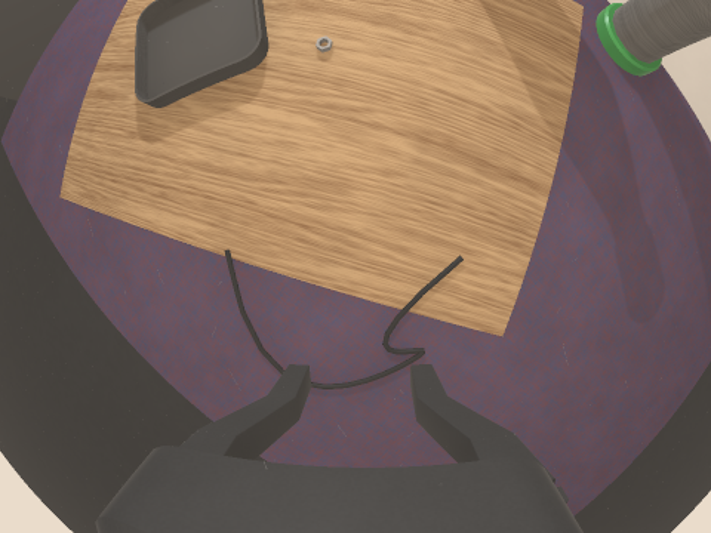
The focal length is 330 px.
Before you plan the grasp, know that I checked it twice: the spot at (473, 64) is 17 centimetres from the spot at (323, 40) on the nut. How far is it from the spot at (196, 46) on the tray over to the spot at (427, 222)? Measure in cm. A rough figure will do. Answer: 36
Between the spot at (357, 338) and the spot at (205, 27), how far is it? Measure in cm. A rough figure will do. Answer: 43
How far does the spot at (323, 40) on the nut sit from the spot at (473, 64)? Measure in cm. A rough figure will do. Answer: 17
